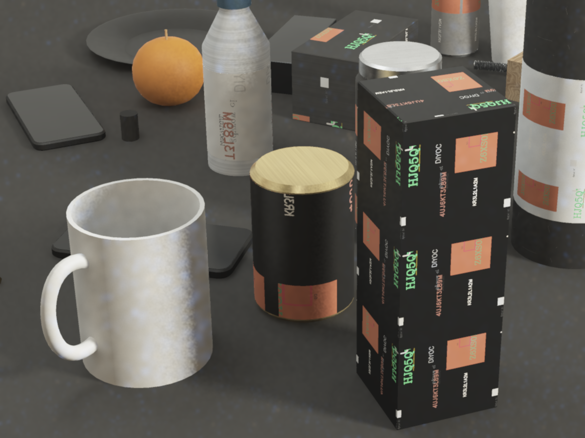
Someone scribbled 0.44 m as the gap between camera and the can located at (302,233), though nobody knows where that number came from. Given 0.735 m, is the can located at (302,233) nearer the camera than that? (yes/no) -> No
